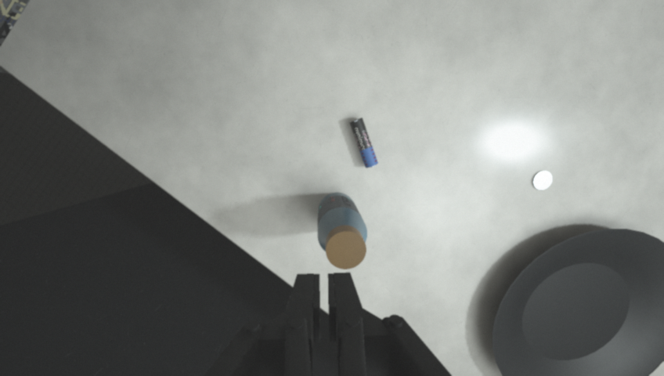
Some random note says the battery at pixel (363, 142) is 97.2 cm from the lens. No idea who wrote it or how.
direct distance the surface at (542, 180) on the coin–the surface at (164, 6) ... 42.8 cm.
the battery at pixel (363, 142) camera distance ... 25.7 cm.
